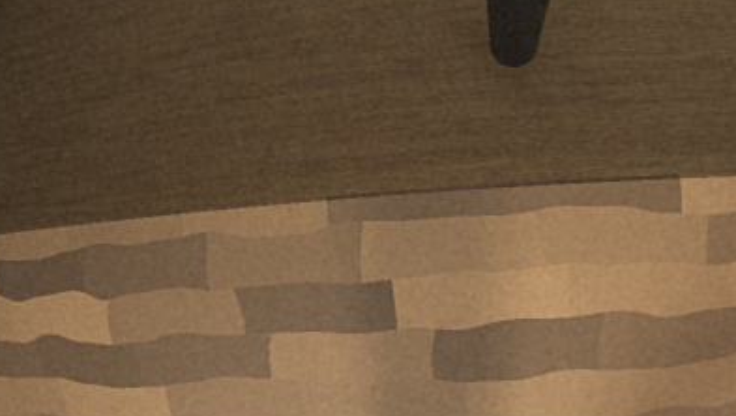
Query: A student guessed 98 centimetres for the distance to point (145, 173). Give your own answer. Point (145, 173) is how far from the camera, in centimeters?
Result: 125.1
